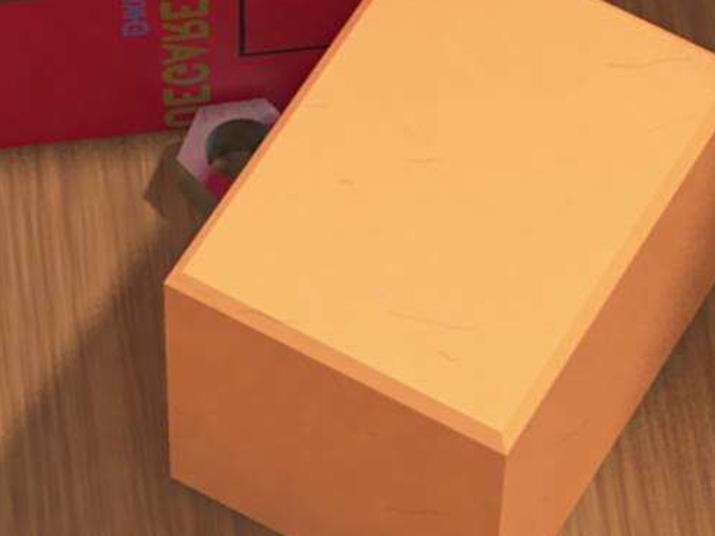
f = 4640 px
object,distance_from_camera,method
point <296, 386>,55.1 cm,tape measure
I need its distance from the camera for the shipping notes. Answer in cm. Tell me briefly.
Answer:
The answer is 55.1 cm.
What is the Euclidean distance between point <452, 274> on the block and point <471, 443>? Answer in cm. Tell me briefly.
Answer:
2.2 cm
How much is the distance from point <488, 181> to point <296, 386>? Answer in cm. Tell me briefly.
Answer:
I get 3.4 cm.
